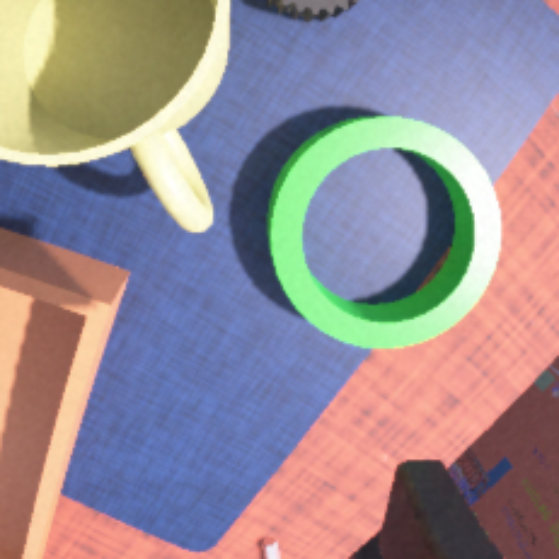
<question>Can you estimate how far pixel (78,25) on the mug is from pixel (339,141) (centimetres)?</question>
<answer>11.8 centimeters</answer>
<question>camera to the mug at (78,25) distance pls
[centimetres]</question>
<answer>21 centimeters</answer>
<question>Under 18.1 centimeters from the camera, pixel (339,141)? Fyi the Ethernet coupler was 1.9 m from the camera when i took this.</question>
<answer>nope</answer>
